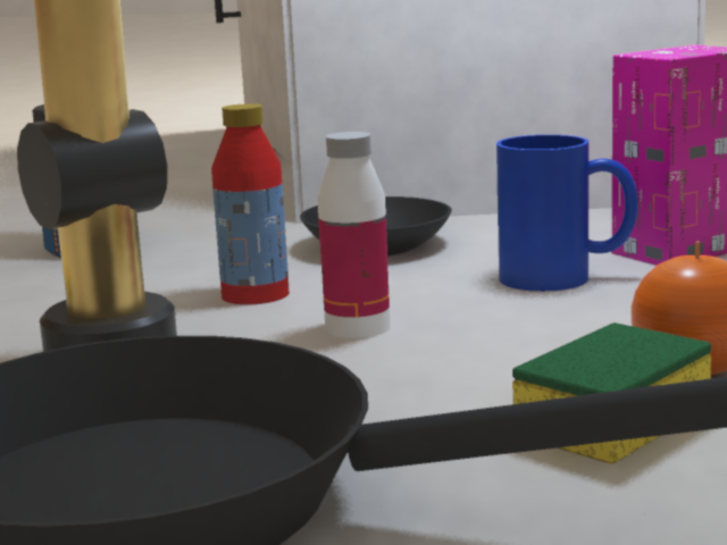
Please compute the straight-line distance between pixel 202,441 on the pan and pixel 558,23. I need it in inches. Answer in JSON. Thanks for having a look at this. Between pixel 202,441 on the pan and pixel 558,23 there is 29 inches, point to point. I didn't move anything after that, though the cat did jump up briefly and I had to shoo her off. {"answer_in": 29}
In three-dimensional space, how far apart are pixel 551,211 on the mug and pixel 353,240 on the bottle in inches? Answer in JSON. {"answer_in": 7.9}
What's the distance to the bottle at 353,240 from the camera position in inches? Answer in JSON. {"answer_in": 38.3}
